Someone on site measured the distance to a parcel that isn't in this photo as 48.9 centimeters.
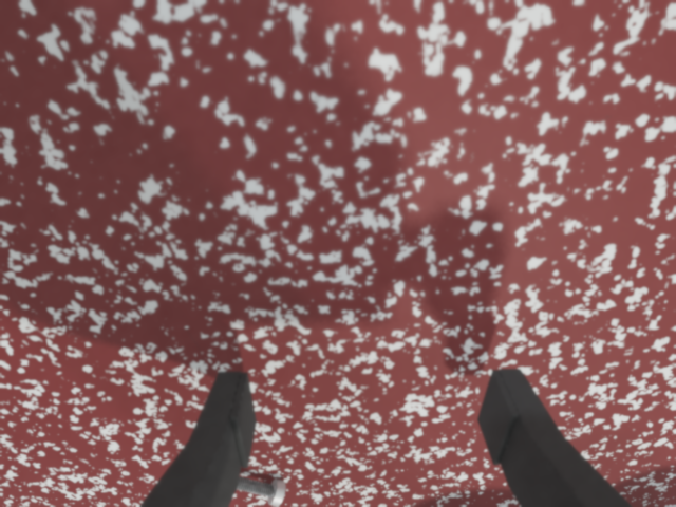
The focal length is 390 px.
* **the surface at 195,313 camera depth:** 11.5 centimeters
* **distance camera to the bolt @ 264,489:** 16.1 centimeters
